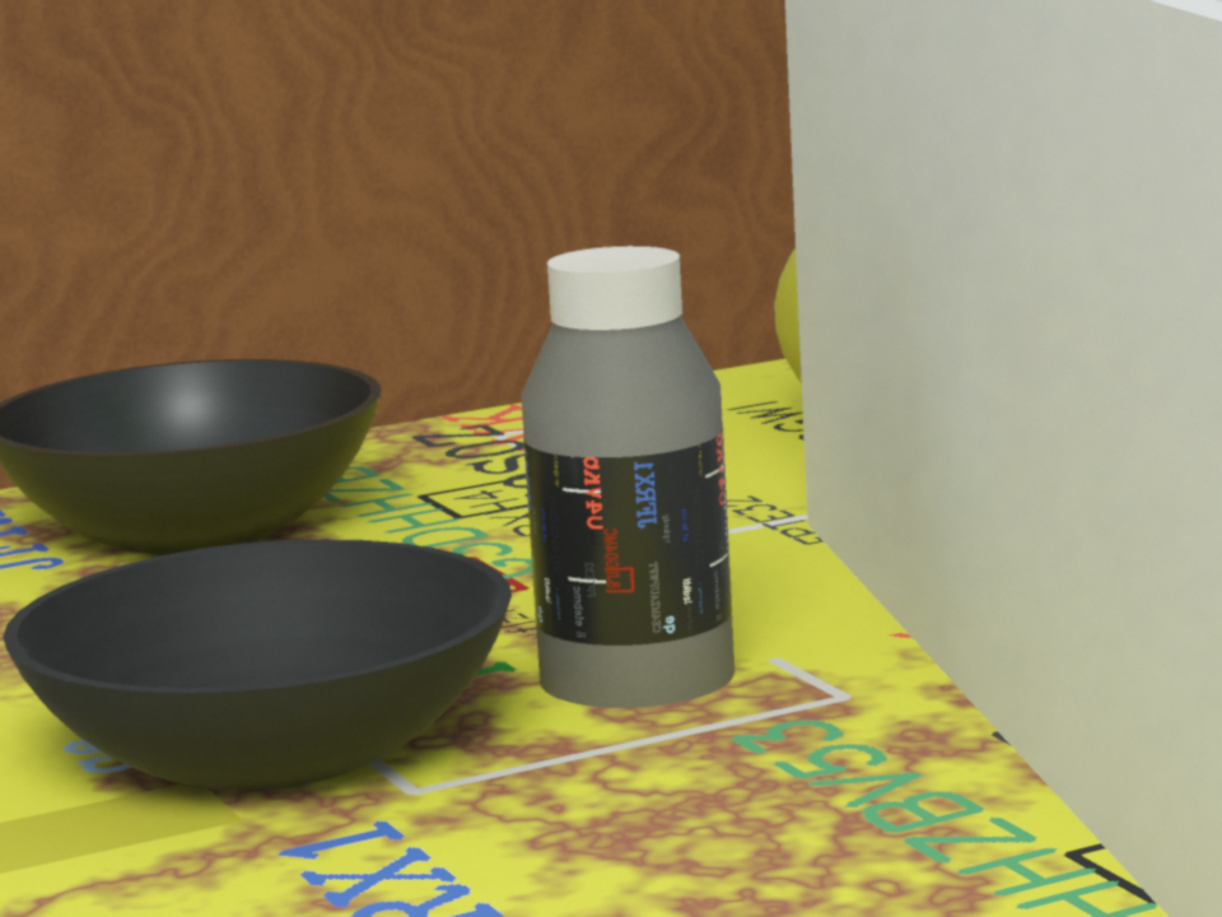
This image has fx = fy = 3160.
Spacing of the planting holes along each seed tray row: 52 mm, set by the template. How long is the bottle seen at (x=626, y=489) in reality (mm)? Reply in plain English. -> Along its longest axis, the bottle seen at (x=626, y=489) measures 105 mm.
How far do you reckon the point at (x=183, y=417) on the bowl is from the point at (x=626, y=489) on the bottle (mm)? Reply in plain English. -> Between the point at (x=183, y=417) on the bowl and the point at (x=626, y=489) on the bottle, the distance is 259 mm.
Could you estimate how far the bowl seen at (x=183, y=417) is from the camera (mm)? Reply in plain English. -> The camera depth at the bowl seen at (x=183, y=417) is 932 mm.
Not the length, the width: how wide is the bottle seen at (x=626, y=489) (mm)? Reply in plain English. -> Measured across, the bottle seen at (x=626, y=489) comes to 46 mm.
